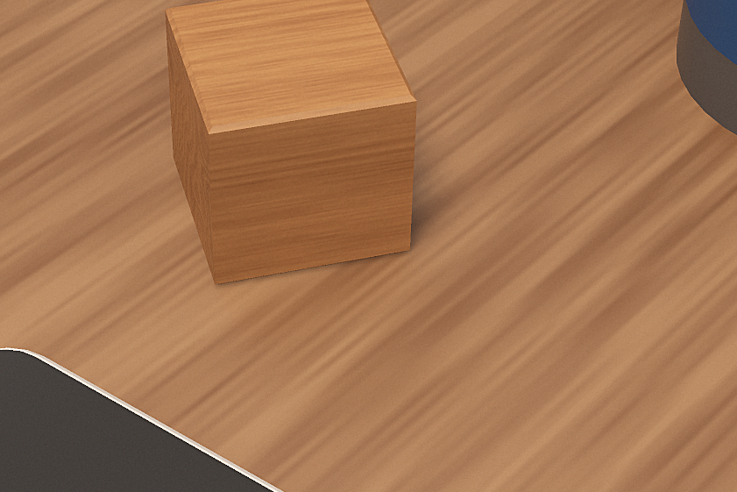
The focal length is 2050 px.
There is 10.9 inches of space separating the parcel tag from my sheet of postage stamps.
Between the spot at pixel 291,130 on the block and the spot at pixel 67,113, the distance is 2.7 inches.
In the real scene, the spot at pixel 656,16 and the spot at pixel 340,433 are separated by 5.1 inches, point to point.
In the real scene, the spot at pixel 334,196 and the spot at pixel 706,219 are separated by 2.7 inches, point to point.
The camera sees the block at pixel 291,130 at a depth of 13 inches.
